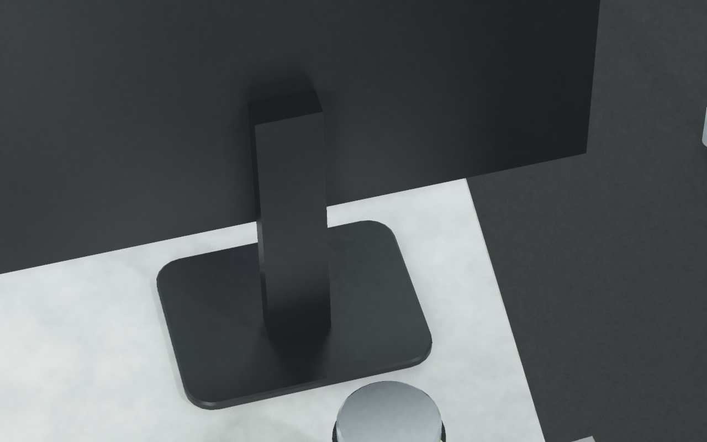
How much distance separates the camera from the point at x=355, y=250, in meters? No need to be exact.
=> The point at x=355, y=250 sits about 2 m away.
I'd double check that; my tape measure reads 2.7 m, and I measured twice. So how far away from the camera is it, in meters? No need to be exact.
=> The camera is 2.7 m from the point at x=355, y=250.
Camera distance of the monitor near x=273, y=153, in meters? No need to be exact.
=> The camera is 2.4 m from the monitor near x=273, y=153.
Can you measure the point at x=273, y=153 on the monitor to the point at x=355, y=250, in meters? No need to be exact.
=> Straight line: 0.4 m.
